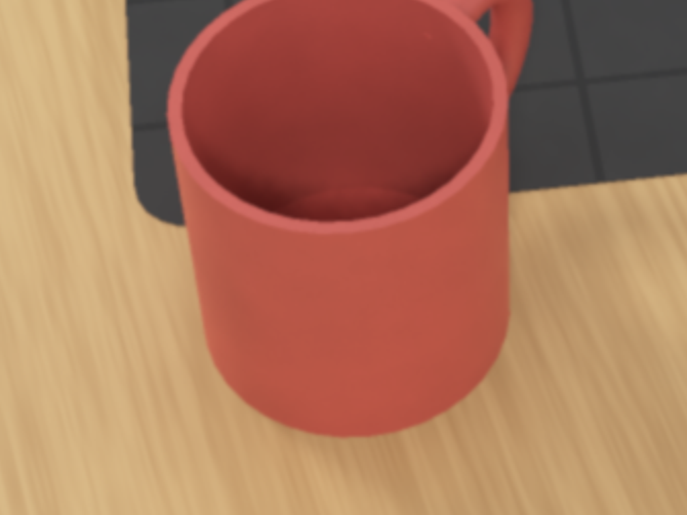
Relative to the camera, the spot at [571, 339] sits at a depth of 0.616 m.
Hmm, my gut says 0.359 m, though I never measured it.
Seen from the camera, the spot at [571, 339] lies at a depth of 0.616 m.
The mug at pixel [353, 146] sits 0.63 m from the camera.
